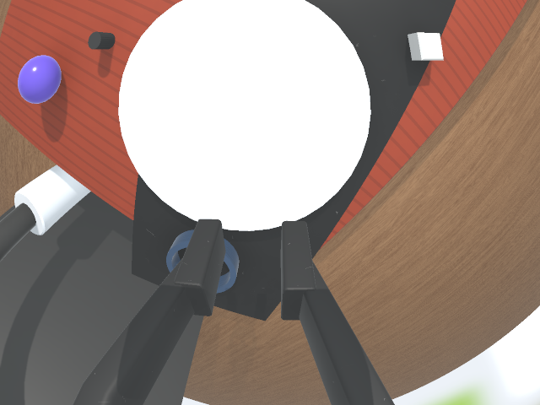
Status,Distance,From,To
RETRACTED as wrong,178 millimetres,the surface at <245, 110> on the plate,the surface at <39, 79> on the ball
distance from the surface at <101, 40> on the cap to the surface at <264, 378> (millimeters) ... 2970
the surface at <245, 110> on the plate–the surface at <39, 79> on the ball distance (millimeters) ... 229
